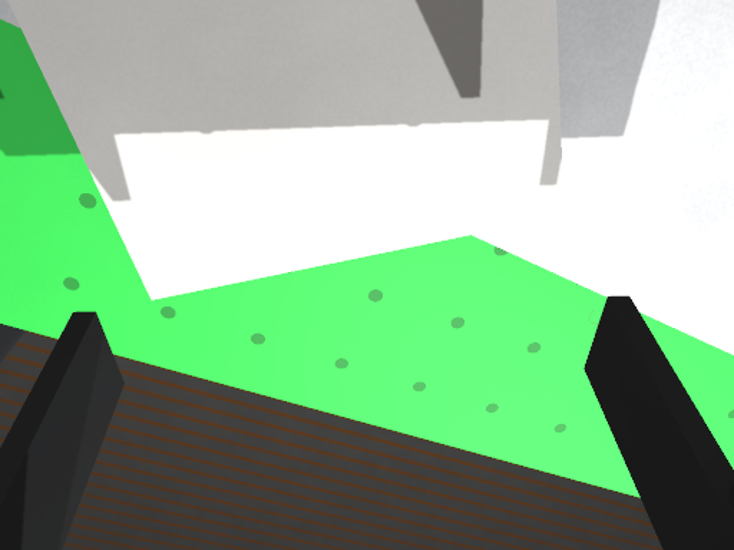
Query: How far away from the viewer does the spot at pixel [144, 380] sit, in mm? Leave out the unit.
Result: 1128
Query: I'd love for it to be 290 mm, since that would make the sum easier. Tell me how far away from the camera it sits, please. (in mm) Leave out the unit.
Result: 1128
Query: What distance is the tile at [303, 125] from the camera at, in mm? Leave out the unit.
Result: 115
